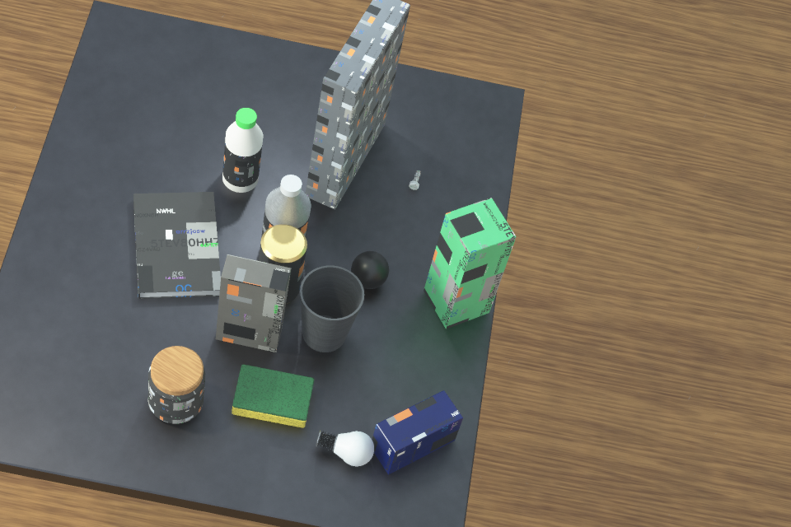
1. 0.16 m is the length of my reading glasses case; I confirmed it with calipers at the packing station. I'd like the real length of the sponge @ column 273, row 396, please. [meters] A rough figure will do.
0.1 m
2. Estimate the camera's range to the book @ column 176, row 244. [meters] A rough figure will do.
2.4 m
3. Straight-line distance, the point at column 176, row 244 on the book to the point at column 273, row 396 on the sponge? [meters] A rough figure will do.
0.3 m
